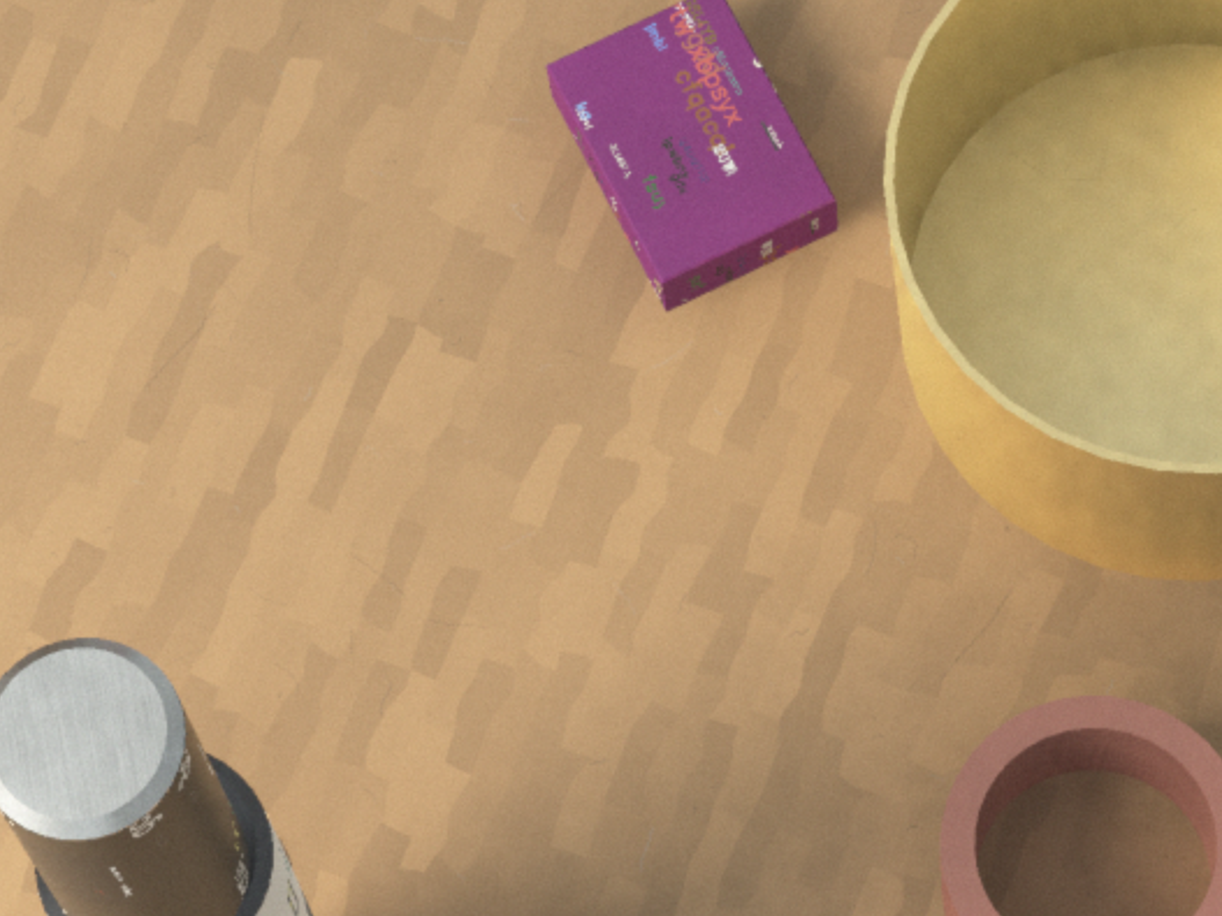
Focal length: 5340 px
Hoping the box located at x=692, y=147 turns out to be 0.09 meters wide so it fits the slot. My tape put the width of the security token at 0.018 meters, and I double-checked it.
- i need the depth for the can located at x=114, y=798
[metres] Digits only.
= 1.33
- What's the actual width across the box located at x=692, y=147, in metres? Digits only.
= 0.07
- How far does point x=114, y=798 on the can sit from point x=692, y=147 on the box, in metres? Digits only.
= 0.51
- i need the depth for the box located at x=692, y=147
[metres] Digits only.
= 1.79
